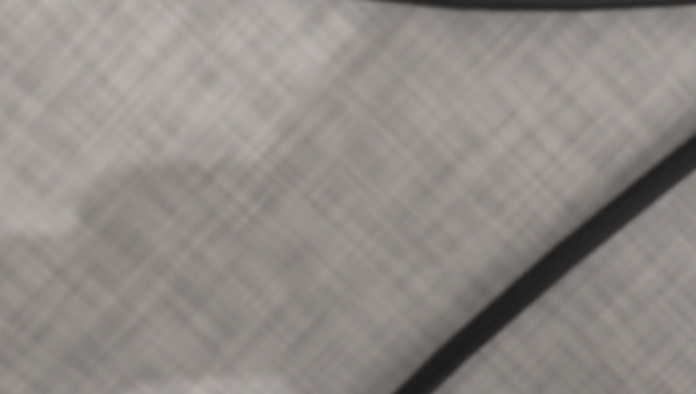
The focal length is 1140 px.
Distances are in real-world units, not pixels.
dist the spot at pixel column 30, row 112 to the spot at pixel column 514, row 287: 6 cm.
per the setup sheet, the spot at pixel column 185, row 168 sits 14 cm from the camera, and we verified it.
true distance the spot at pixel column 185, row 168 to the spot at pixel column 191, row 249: 1 cm.
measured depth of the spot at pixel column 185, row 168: 14 cm.
